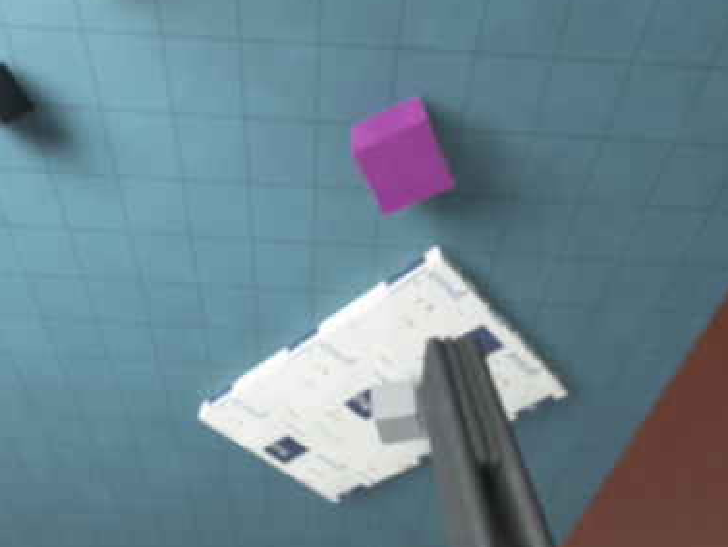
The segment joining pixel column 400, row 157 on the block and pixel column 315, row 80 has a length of 2.5 inches.
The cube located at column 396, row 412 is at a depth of 13.2 inches.
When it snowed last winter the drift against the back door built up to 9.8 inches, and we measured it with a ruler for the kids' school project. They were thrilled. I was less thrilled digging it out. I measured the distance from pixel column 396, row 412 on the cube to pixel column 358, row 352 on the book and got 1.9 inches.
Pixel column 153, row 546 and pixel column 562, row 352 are 19.4 inches apart.
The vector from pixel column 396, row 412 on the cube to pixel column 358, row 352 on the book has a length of 1.9 inches.
